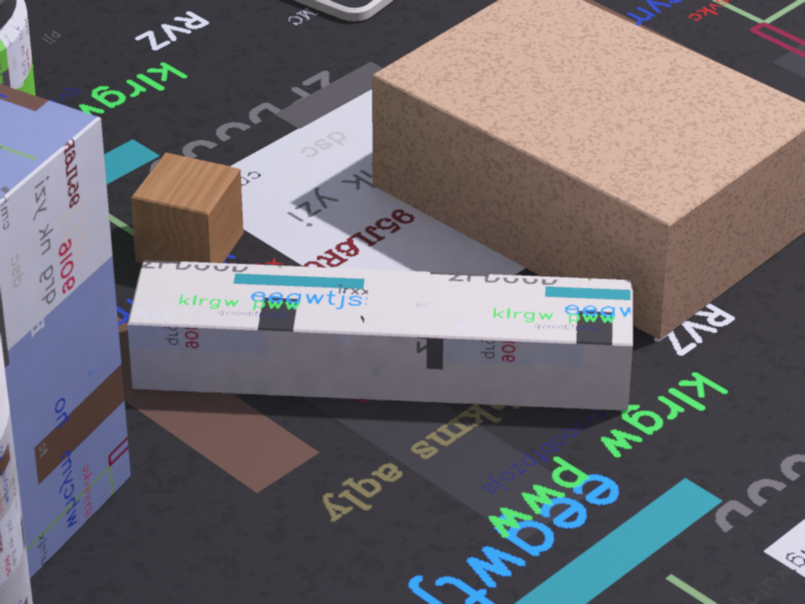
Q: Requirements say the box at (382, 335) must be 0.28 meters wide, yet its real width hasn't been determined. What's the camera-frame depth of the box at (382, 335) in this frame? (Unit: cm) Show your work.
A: Actual span ≈ 5.6 cm
Edges: (377, 399), (382, 269)
Span in pixels = √((382 − 377)² + (399 − 269)²) = 130 px
Focal length ≈ 2650 px
Distance from the camera = focal length × actual span / span in pixels = 2650 × 5.6 / 130 = 114.2 cm
